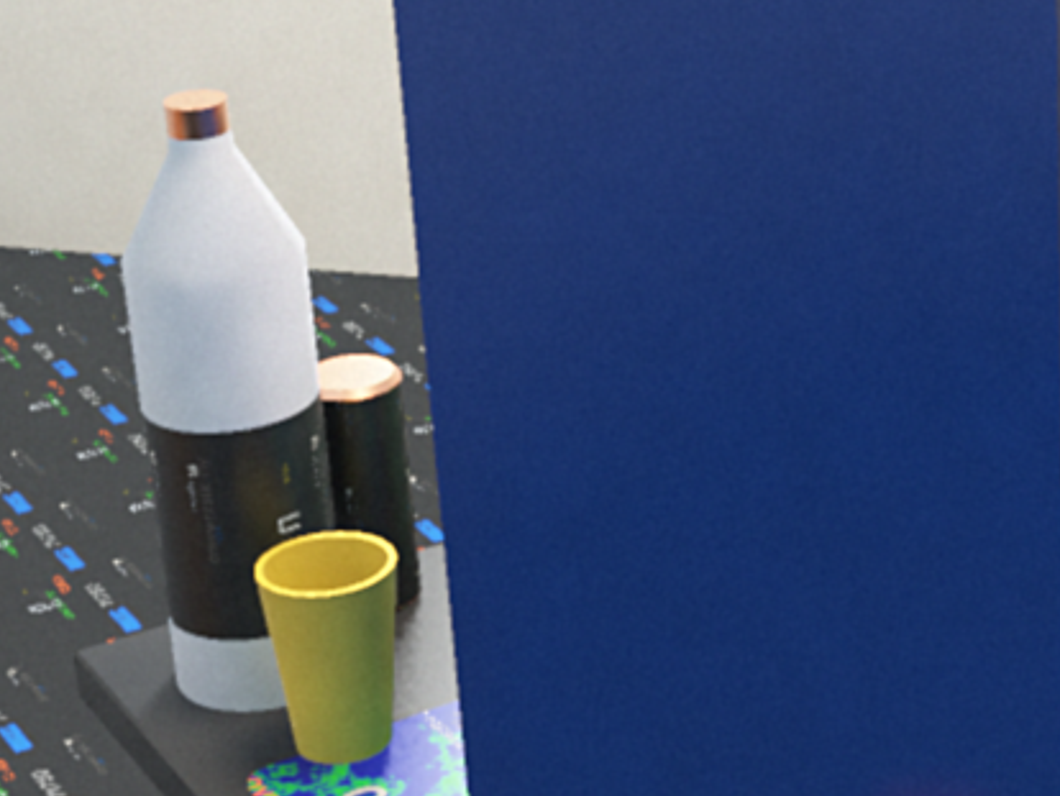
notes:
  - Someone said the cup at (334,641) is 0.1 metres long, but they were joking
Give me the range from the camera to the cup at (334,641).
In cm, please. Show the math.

Real size ~ 11.1 cm
Edges: (326, 533), (326, 761)
Size in pixels = 761 - 533 = 228 px
Focal length ~ 3070 px
Distance = focal length * real size / size in pixels = 3070 * 11.1 / 228 = 149.5 cm
